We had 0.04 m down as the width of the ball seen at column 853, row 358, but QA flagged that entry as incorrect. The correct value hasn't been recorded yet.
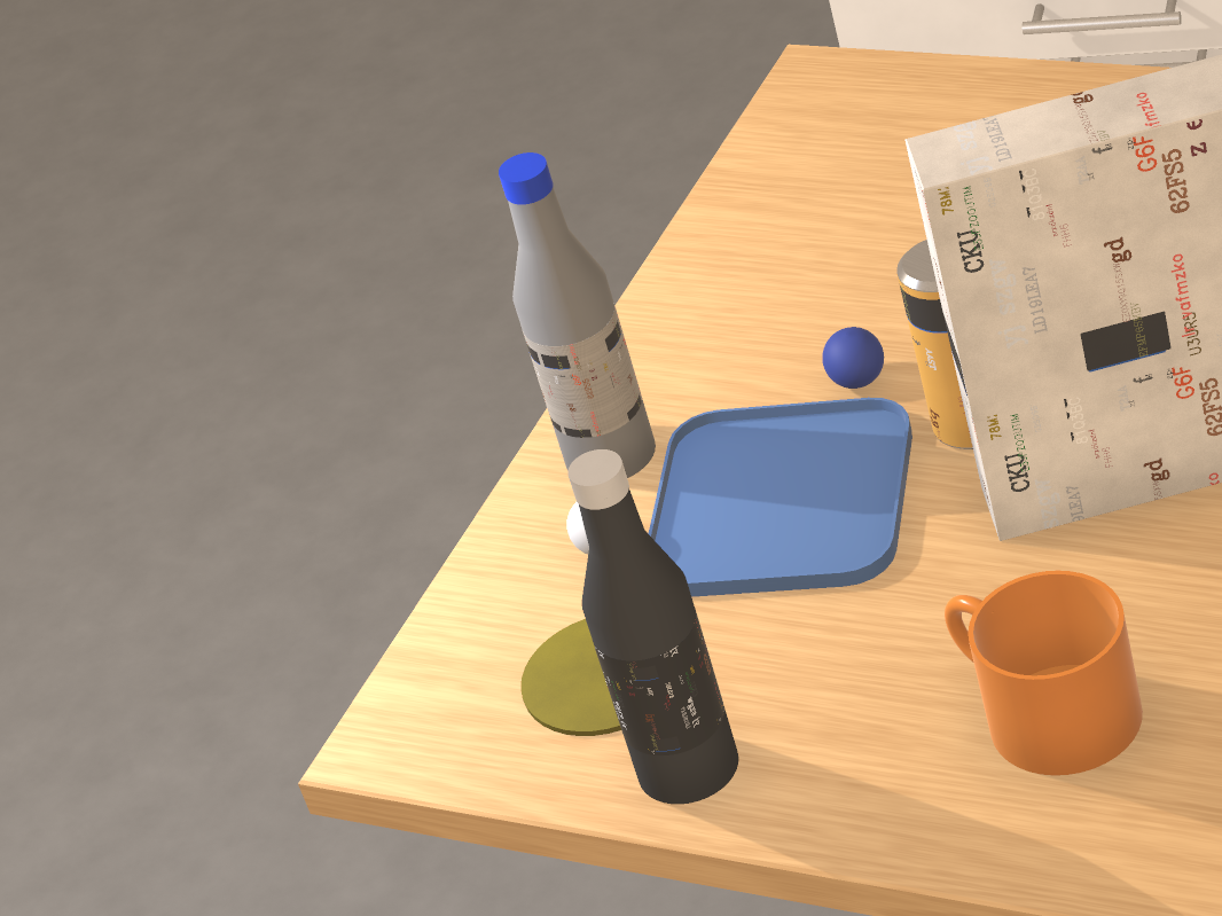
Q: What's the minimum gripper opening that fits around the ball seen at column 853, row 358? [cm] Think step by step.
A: Depth ≈ 221.2 cm
Endpoints: (822, 357), (883, 357)
Span in pixels = 883 - 822 = 61 px
Focal length ≈ 3450 px
True span = depth × span in pixels / focal length = 221.2 × 61 / 3450 = 3.9 cm
